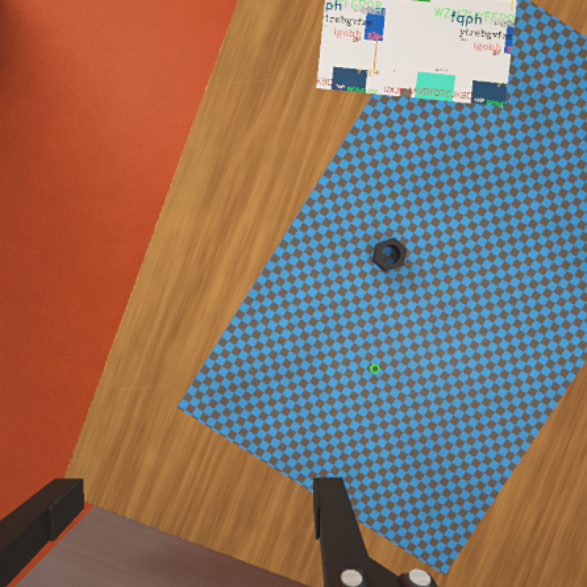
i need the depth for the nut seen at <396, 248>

Maybe 40.6 cm.

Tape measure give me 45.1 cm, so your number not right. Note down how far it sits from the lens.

Based on your figure, 45.1 cm.

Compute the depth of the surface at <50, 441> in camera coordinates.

Depth: 123.7 cm.

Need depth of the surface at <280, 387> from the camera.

46.7 cm from the camera.

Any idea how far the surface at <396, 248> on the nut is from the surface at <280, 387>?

It comes to 22.4 cm.

